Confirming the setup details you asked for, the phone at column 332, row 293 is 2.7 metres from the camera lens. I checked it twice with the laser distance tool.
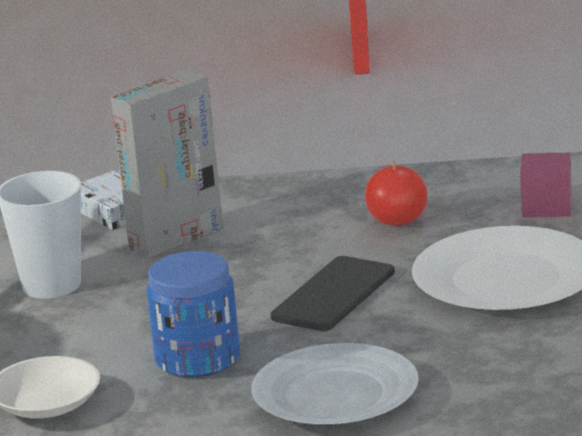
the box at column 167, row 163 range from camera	2.81 metres
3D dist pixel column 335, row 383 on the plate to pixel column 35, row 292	0.4 metres
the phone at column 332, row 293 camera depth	2.7 metres
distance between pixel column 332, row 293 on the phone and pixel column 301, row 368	0.16 metres
